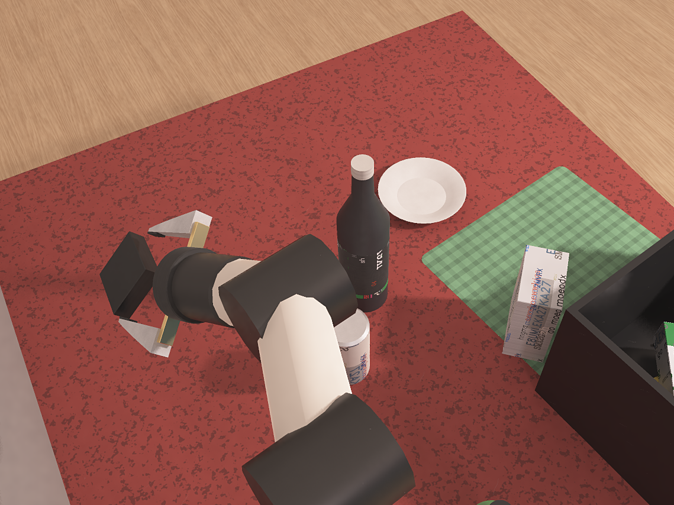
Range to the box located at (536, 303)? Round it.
About 101cm.
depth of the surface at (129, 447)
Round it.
Roughly 107cm from the viewpoint.
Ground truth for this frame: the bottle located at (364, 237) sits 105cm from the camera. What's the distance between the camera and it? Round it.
It's 105cm away.
